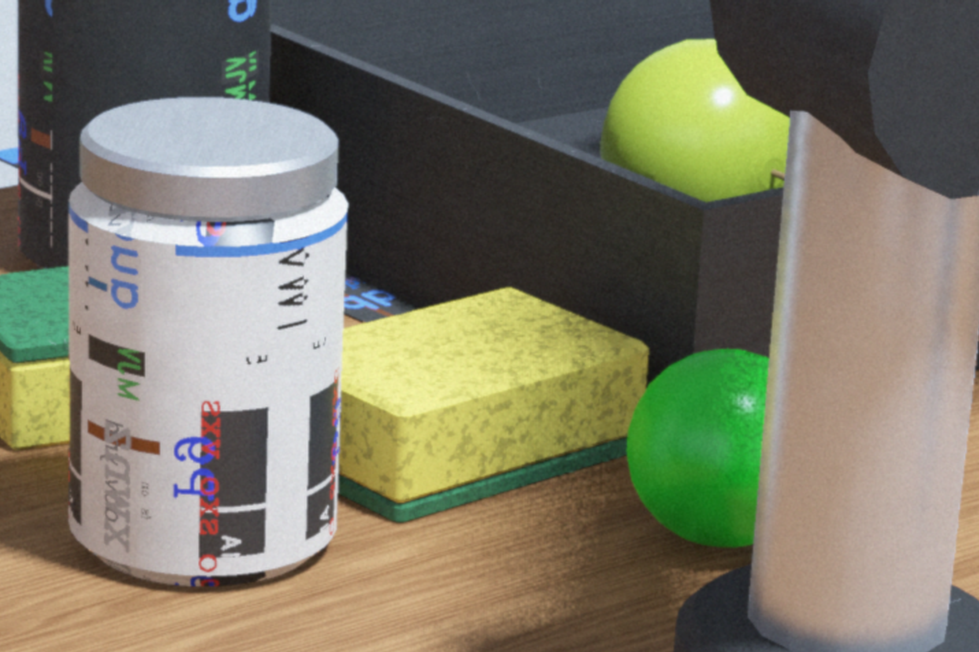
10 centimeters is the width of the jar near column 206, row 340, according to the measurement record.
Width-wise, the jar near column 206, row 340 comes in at 10 centimeters.
